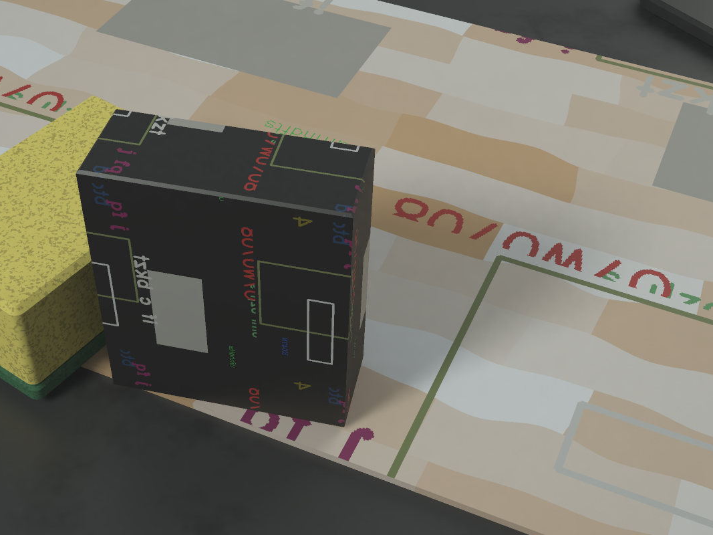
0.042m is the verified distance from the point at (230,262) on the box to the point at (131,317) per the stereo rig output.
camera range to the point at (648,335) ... 0.365m
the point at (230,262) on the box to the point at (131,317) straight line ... 0.042m
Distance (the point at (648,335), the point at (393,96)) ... 0.154m
